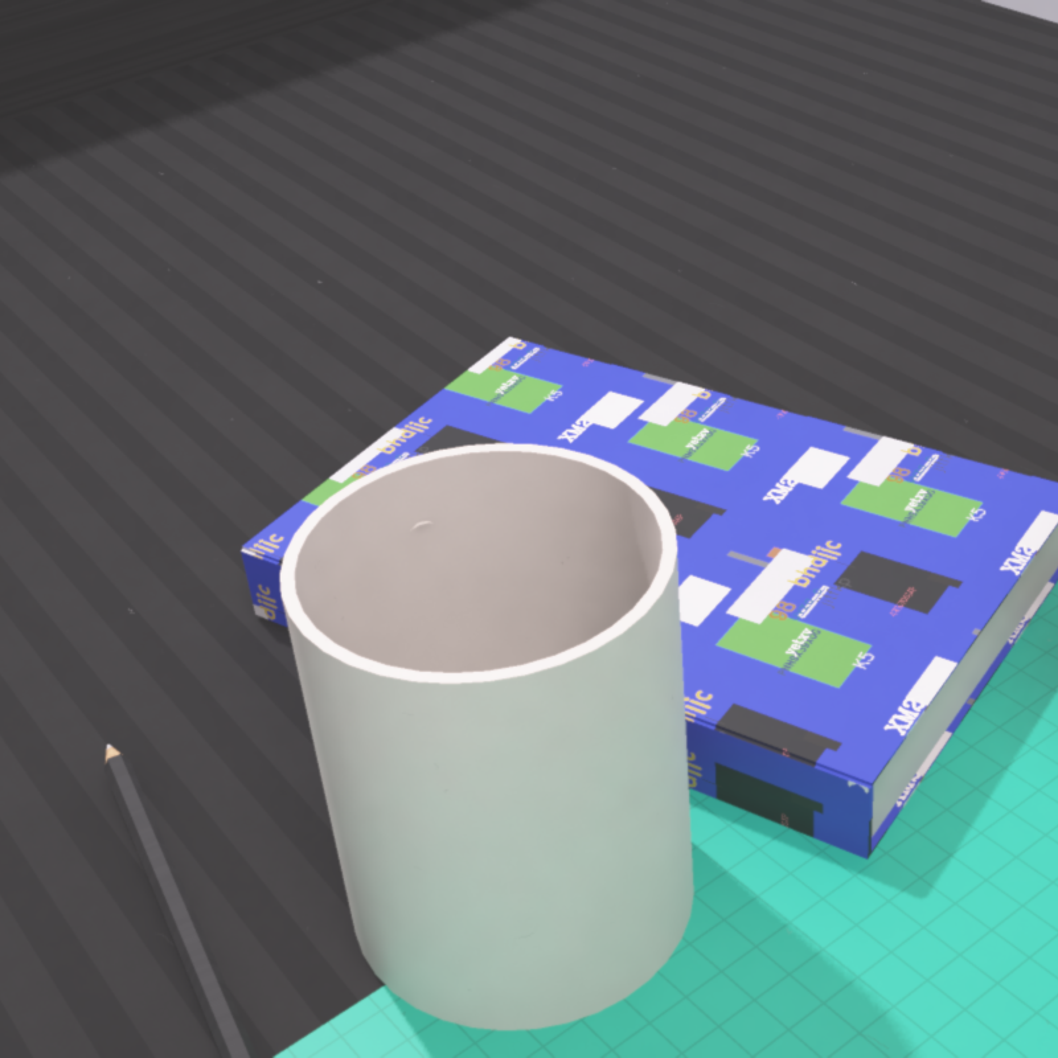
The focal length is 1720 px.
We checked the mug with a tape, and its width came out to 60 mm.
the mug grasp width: 60 mm
